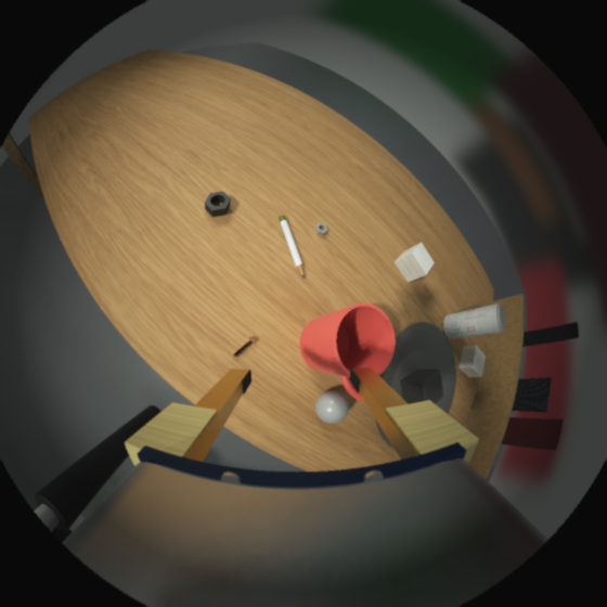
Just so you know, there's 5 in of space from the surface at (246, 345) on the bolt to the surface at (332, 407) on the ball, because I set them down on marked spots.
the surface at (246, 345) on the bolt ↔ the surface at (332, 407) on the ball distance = 5 in
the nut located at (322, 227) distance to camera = 12.6 in
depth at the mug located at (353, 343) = 11.2 in
